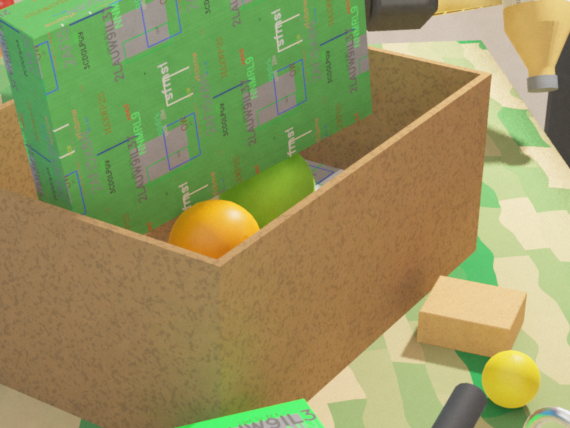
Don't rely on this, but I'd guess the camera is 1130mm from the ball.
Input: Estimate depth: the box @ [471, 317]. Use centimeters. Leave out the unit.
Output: 111
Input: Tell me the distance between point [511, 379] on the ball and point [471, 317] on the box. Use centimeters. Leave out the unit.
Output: 9.5
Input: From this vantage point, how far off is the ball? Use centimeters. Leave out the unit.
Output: 102.6
